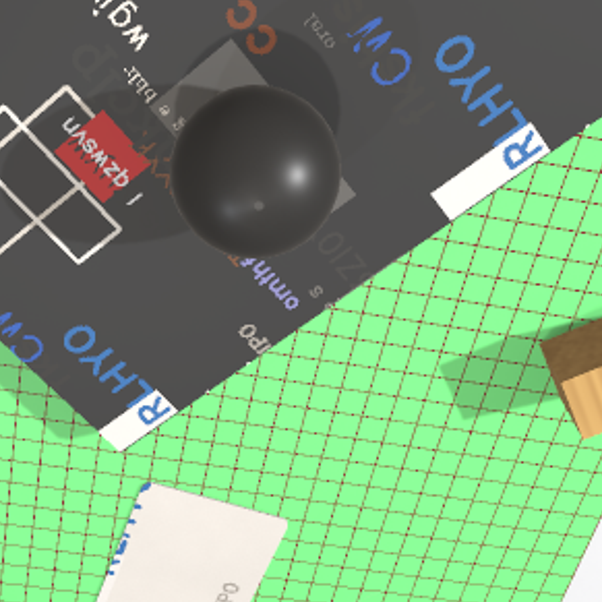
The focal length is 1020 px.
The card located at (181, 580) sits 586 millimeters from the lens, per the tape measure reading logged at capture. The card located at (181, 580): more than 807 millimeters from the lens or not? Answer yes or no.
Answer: No
